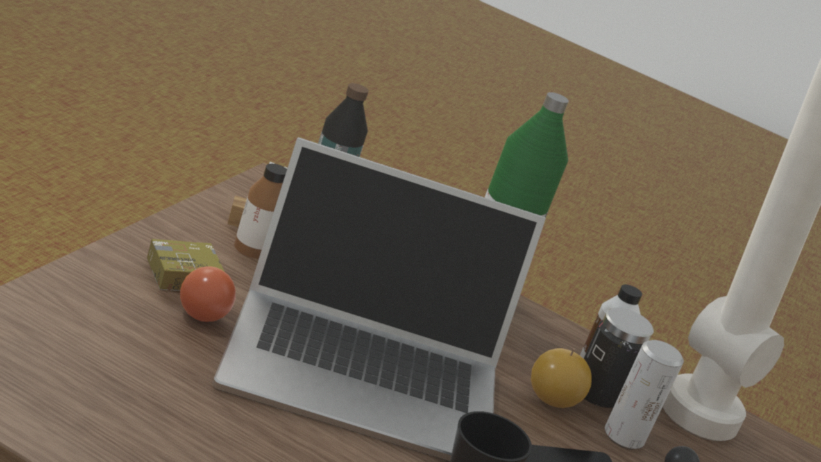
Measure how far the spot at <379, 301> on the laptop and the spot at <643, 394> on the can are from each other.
roughly 0.35 m
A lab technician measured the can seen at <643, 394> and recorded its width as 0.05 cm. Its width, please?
It looks closer to 0.05 m, so I'd double-check that 0.05 cm.
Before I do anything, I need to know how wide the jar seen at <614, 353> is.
0.06 m
